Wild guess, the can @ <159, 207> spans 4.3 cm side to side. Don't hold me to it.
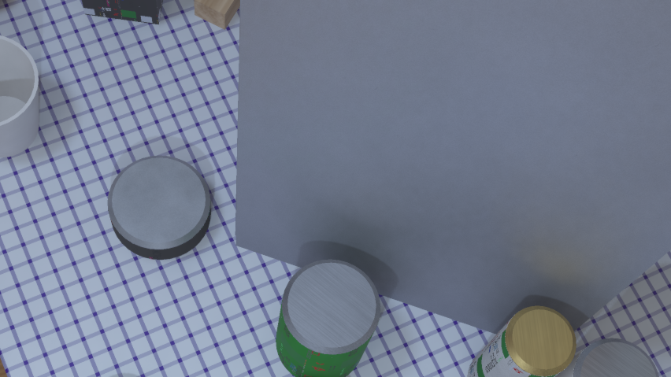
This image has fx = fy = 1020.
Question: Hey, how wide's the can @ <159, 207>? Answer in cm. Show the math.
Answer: Depth ~ 85.2 cm
Endpoints: (108, 207), (210, 207)
Size in the image = 210 - 108 = 102 px
Real size = depth * size in the image / focal length = 85.2 * 102 / 1020 = 8.5 cm
